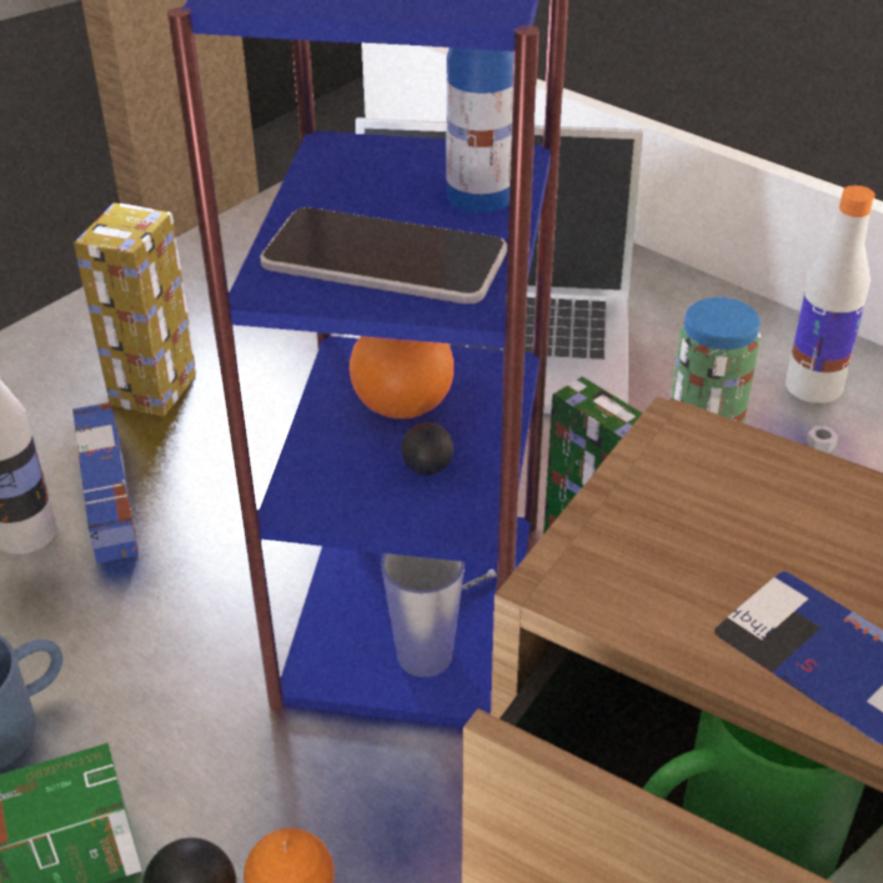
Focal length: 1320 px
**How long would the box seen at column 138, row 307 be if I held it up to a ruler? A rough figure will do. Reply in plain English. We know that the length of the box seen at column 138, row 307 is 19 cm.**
According to the information above, 19 cm.

